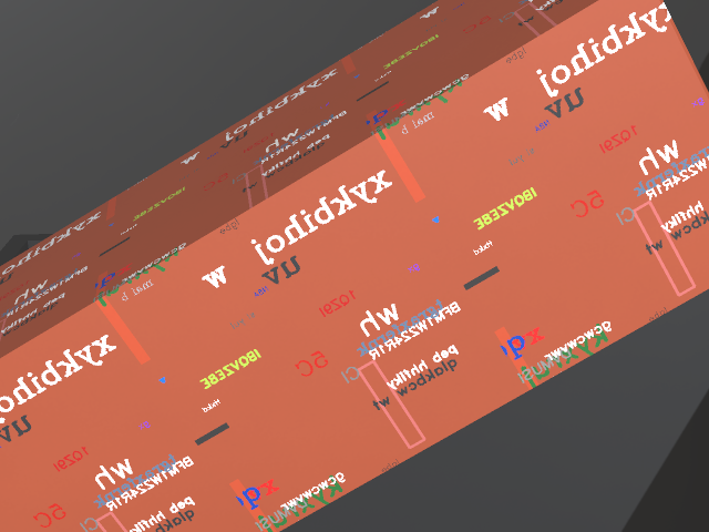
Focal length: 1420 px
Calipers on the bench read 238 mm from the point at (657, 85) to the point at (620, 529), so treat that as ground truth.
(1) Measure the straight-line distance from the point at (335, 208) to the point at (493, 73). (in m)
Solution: Straight line: 0.05 metres.
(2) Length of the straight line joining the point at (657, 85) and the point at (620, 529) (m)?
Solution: 0.238 metres
